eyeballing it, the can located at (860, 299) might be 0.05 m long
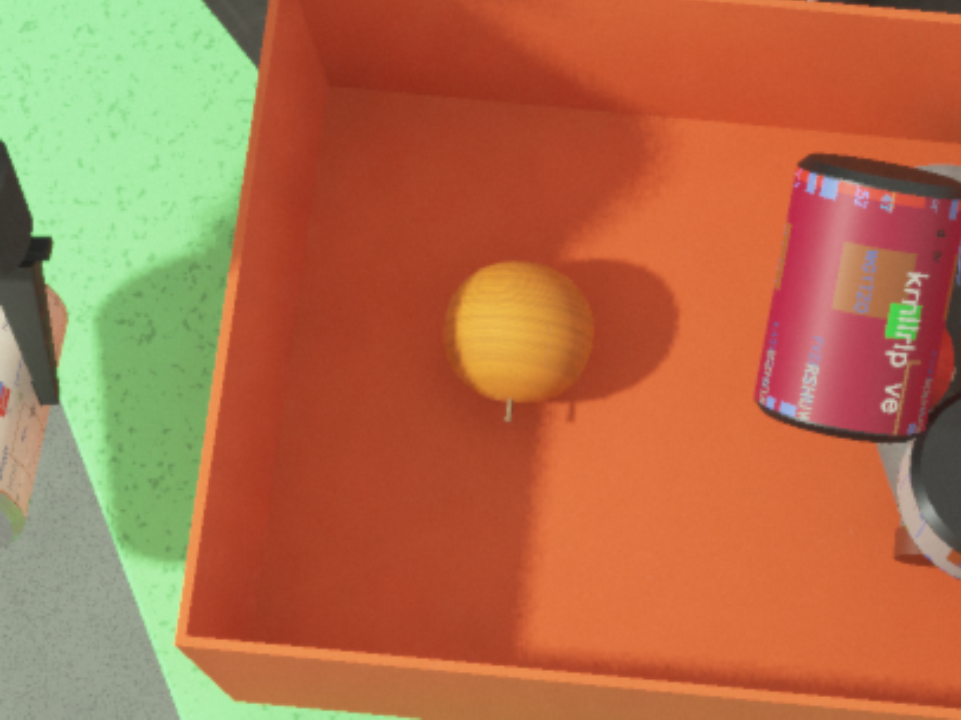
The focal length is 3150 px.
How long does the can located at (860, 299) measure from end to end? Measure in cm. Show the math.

Distance from the camera ≈ 130.7 cm
Endpoints: (834, 436), (886, 162)
Apparent size = √((886 − 834)² + (436 − 162)²) = 279 px
Physical size = distance from the camera × apparent size ÷ focal length = 130.7 × 279 ÷ 3150 = 11.6 cm
